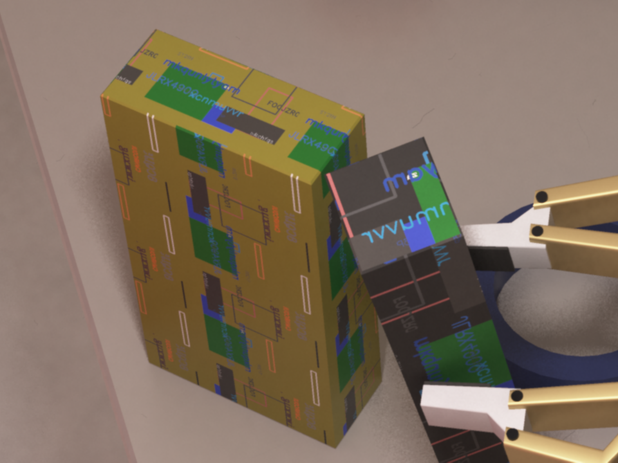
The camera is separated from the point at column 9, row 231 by 230.1 centimeters.
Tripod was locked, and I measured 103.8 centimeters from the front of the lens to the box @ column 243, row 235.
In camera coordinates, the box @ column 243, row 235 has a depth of 103.8 centimeters.
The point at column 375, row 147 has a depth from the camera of 123 centimeters.
